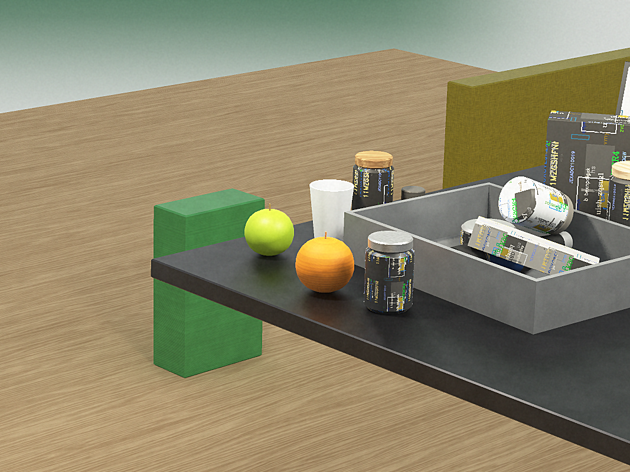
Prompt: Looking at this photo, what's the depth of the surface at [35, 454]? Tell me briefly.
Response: Estimated at 443 cm.

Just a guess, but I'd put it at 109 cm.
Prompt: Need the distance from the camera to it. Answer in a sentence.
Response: It's about 443 cm away.

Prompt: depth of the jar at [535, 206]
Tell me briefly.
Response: Somewhere near 274 cm.

